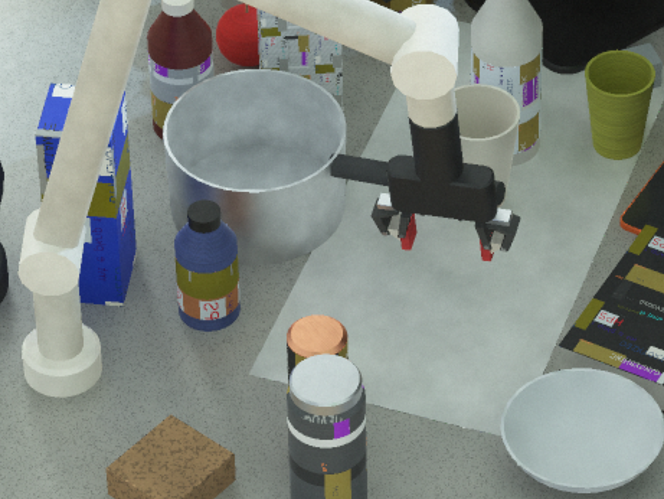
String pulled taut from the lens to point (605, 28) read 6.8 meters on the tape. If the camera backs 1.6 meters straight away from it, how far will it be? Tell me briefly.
That comes to 8.4 meters.
